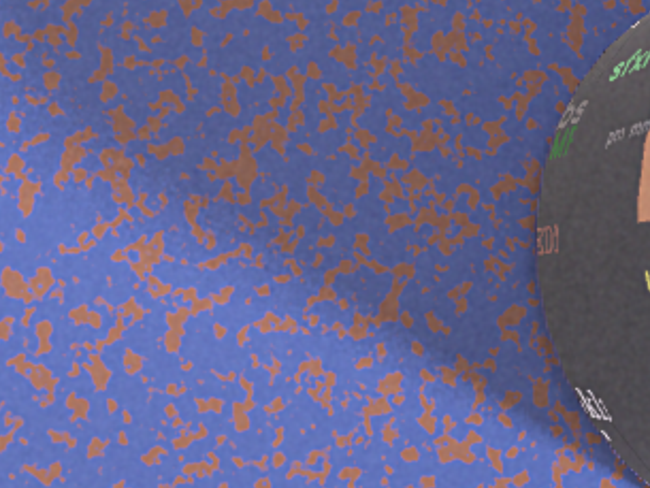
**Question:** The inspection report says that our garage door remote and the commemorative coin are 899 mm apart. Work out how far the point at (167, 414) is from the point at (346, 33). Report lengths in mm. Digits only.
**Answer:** 52

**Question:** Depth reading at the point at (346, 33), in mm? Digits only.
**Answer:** 142

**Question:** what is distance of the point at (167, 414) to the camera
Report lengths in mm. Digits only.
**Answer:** 134

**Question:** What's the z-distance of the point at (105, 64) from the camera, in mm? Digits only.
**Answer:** 135

